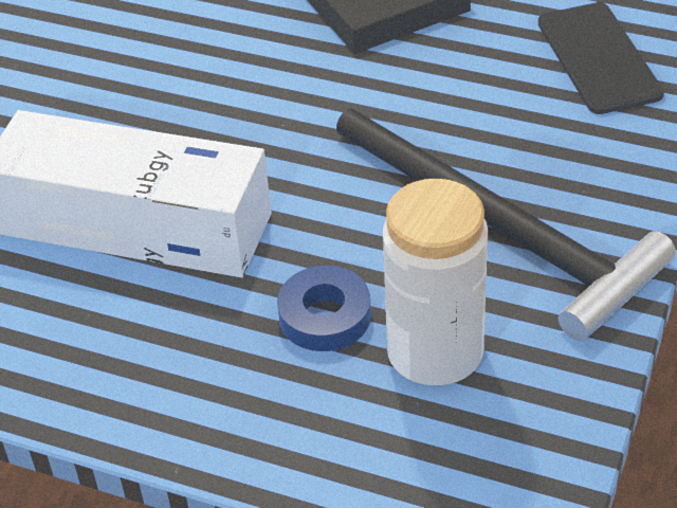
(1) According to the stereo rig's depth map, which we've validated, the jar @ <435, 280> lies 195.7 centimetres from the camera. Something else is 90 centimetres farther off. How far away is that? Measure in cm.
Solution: 285.7 centimetres
